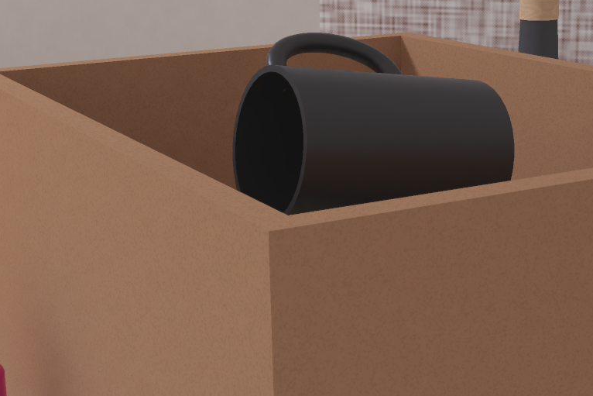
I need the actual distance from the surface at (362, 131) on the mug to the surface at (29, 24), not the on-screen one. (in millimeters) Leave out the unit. 5136
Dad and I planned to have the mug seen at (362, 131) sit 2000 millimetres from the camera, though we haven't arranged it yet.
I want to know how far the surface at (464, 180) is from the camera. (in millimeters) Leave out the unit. 578
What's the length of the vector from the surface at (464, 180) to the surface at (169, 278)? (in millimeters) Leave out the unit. 171
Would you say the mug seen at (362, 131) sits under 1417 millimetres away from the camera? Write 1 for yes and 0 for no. 1
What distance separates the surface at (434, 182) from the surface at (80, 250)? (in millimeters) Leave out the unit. 164
